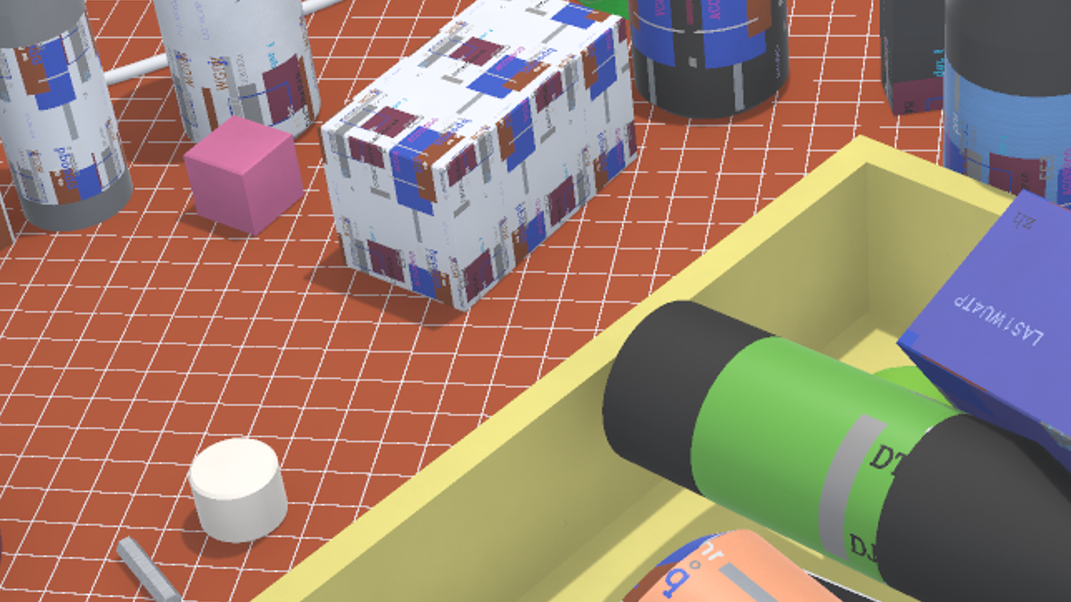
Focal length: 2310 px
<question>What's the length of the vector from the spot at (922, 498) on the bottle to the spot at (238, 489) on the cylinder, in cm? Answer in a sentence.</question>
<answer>The 3D distance between the spot at (922, 498) on the bottle and the spot at (238, 489) on the cylinder comes to 26.9 centimeters.</answer>
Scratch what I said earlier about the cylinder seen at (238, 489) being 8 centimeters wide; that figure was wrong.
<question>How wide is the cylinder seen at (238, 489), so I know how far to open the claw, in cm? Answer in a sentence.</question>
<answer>Width-wise, the cylinder seen at (238, 489) comes in at 3.3 centimeters.</answer>
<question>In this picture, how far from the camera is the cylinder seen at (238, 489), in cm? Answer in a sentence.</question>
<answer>The z-distance from the camera to the cylinder seen at (238, 489) is 86.1 centimeters.</answer>
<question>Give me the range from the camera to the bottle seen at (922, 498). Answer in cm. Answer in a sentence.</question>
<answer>Relative to the camera, the bottle seen at (922, 498) sits at a depth of 70 centimeters.</answer>
